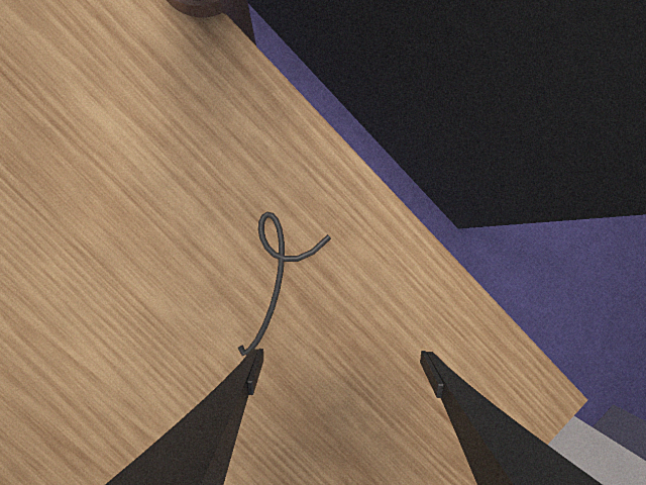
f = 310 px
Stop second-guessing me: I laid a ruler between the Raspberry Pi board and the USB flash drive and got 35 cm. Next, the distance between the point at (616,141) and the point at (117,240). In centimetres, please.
They're about 71.6 cm apart.
